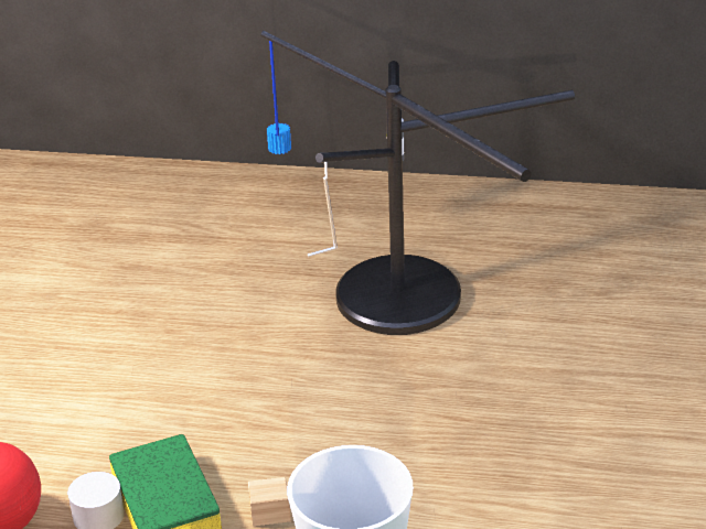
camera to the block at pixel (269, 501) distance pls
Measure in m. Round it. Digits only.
1.18
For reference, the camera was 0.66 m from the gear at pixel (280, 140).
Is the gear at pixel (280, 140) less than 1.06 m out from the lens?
yes
